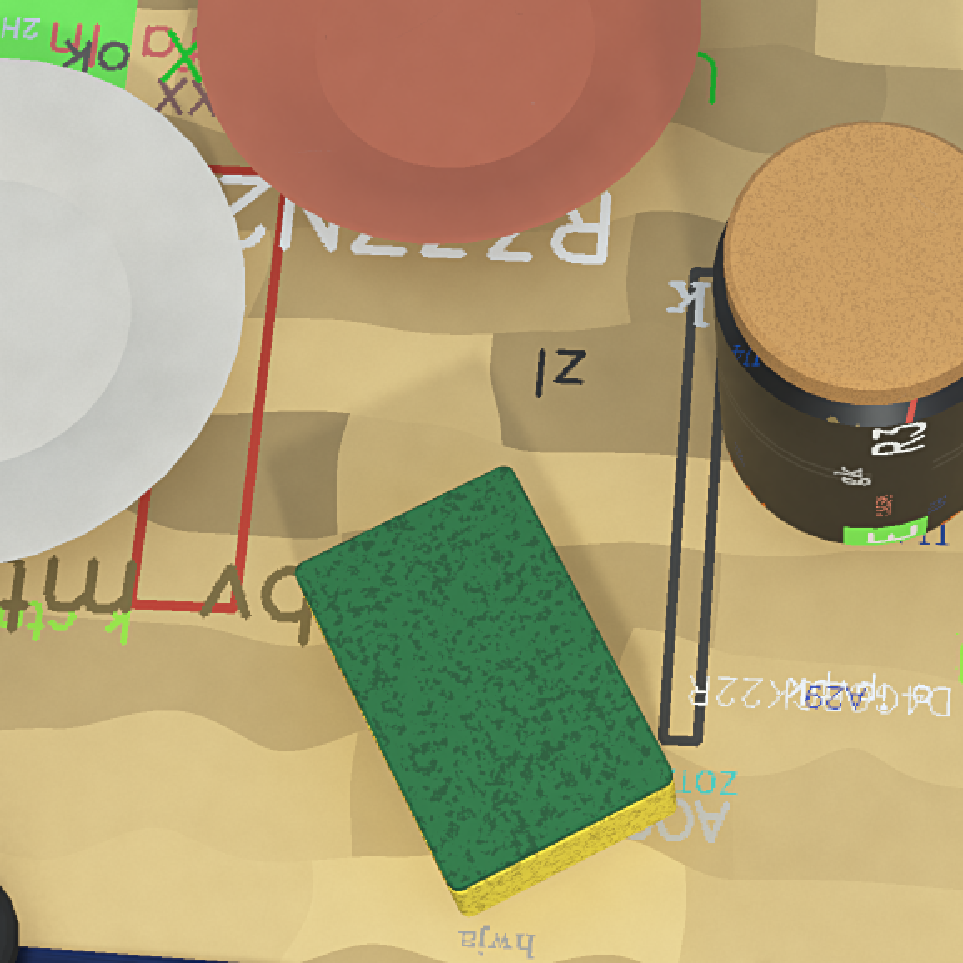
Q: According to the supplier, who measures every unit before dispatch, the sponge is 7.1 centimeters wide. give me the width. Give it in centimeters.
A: 7.1
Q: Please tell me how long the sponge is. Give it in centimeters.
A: 11.4
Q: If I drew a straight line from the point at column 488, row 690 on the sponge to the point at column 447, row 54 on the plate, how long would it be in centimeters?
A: 23
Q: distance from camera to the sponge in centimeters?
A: 91.3
